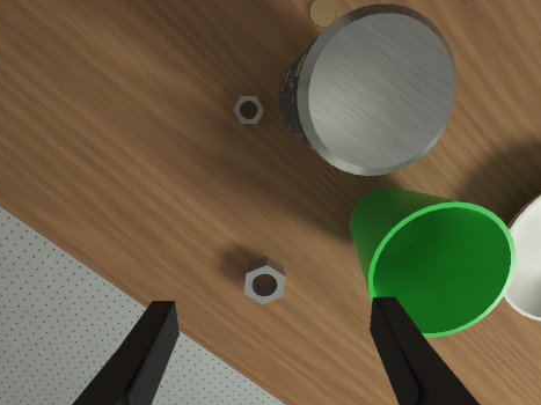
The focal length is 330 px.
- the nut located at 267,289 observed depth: 28.1 cm
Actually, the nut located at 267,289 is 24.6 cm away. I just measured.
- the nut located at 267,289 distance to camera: 24.6 cm
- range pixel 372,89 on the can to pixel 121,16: 16.5 cm
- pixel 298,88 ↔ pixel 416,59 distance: 4 cm
